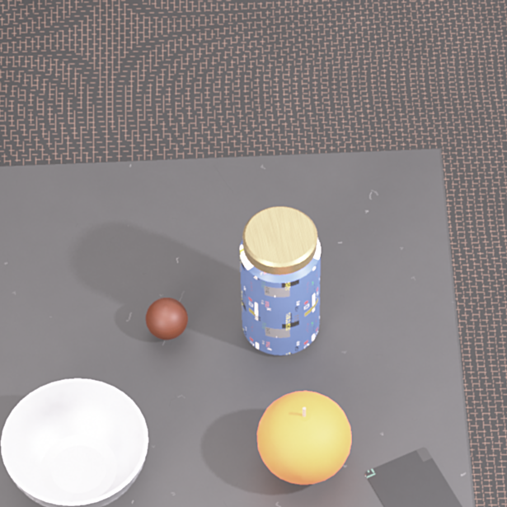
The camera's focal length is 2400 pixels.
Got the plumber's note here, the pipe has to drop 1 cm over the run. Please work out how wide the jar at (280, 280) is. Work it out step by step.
Distance from the camera ≈ 187.7 cm
Endpoints: (241, 280), (319, 280)
Span in the image = 319 - 241 = 78 px
Real span = distance from the camera × span in the image / focal length = 187.7 × 78 / 2400 = 6.1 cm
